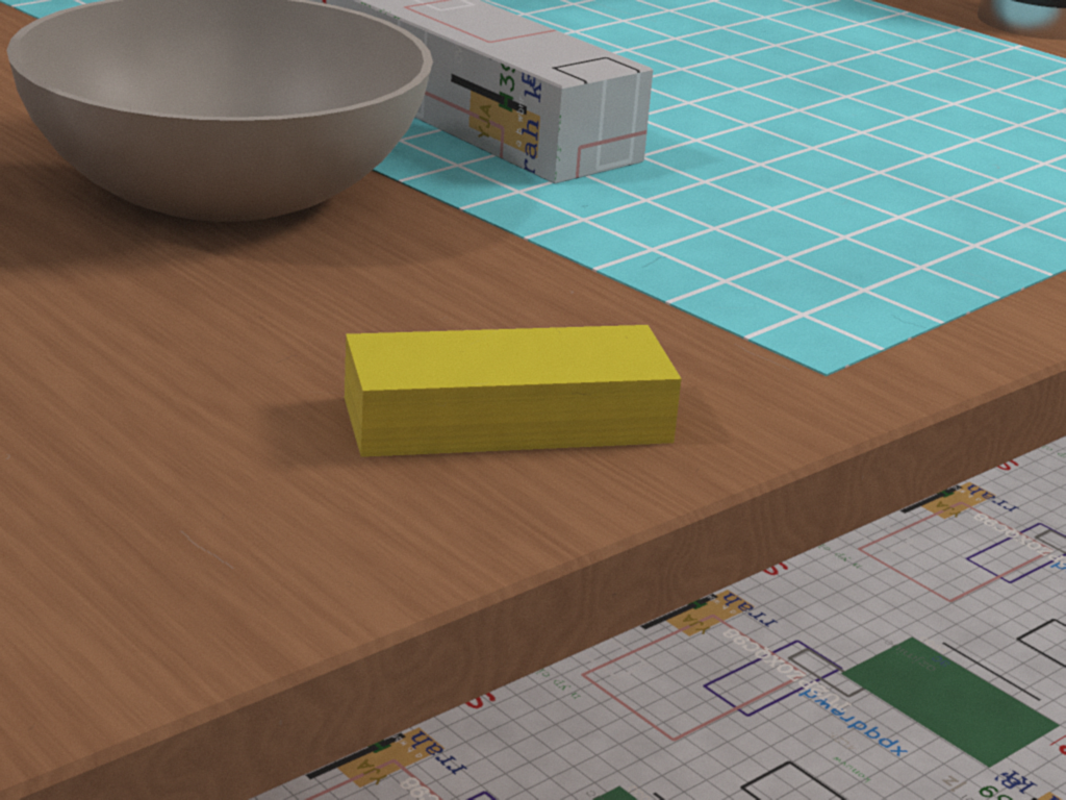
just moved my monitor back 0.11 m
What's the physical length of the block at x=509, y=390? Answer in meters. 0.09
